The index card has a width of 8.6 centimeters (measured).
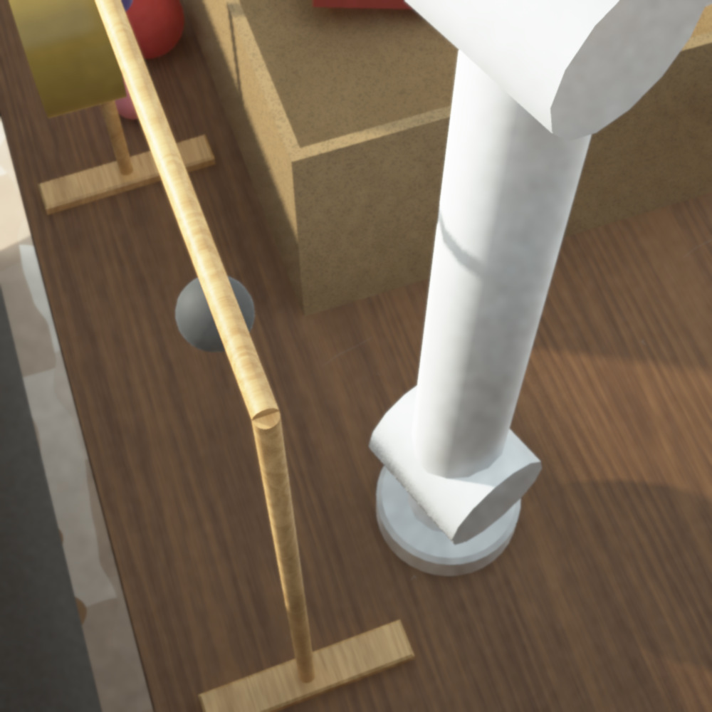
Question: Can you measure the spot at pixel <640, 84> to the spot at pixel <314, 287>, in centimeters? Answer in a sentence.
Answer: A straight line from the spot at pixel <640, 84> to the spot at pixel <314, 287> would be 55.5 centimeters long.

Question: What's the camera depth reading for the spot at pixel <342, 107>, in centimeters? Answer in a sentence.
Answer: The camera depth at the spot at pixel <342, 107> is 118.5 centimeters.

